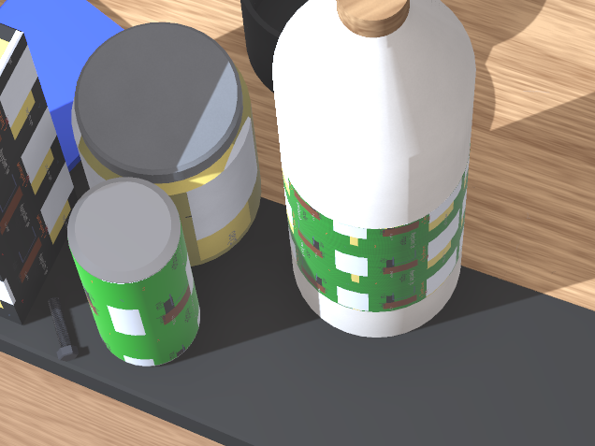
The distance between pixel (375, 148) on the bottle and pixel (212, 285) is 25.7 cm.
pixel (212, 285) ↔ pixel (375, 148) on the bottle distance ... 25.7 cm
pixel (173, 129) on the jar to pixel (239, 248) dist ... 13 cm
